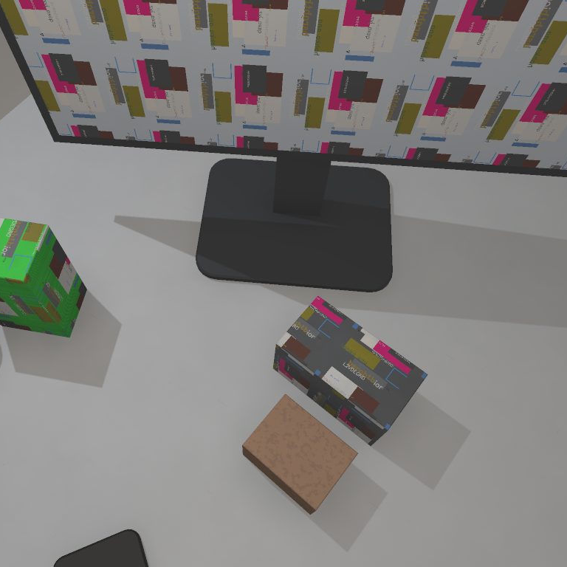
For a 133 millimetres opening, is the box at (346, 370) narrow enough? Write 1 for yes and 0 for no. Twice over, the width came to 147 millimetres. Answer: 0
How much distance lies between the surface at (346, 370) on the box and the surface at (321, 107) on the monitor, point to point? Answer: 284 millimetres
